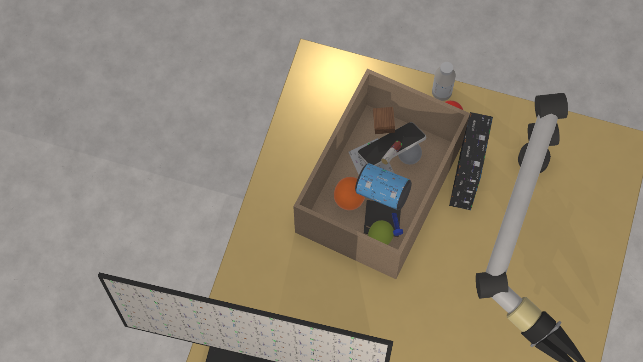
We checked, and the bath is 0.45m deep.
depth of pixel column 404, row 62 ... 3.99m
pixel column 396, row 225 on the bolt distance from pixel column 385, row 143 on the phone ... 0.19m
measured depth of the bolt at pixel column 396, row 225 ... 2.88m
